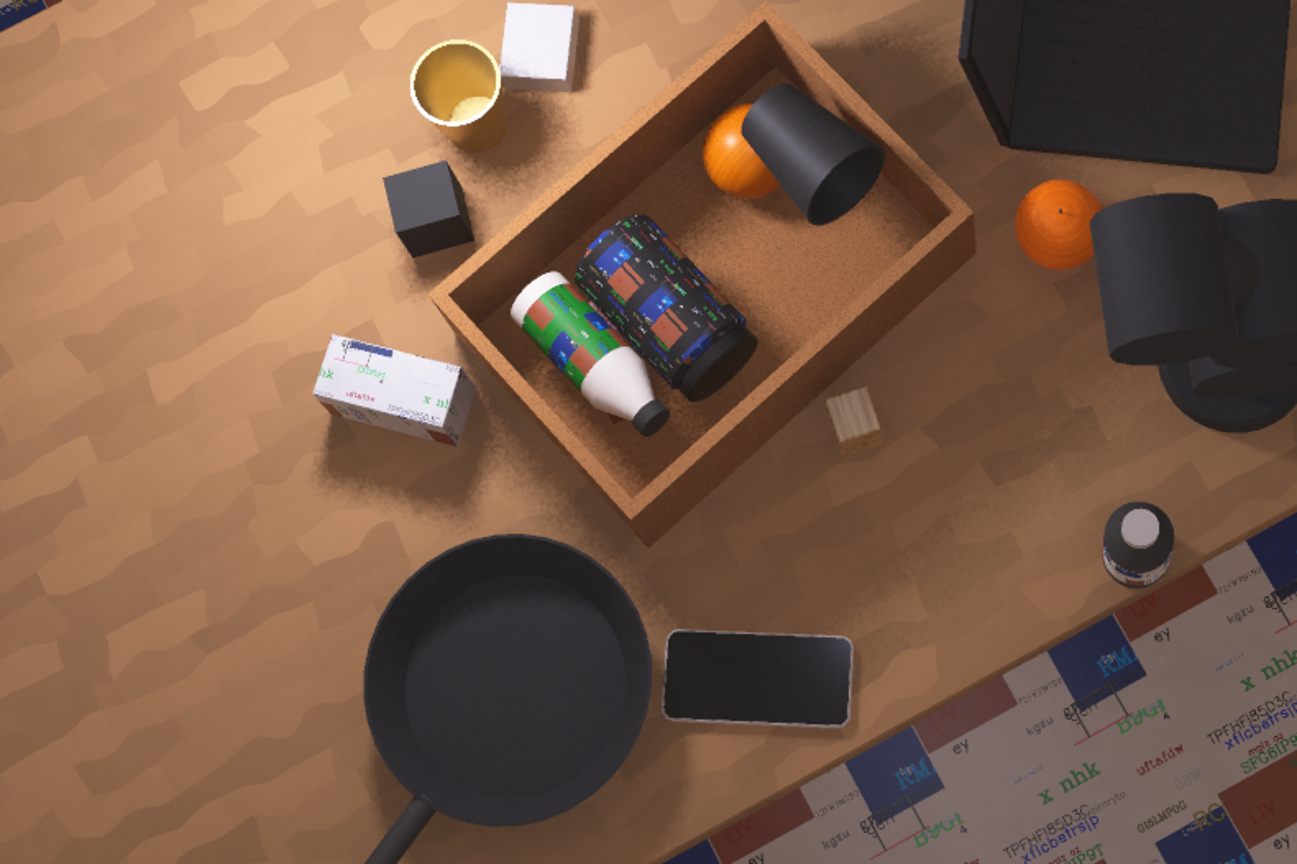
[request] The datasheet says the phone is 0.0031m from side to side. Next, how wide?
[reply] It looks closer to 0.08m, so I'd double-check that 0.0031m.
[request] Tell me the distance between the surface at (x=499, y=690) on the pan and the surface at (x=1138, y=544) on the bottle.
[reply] 0.55m
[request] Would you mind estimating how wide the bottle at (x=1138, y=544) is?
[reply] 0.06m
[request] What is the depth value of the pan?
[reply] 2.56m
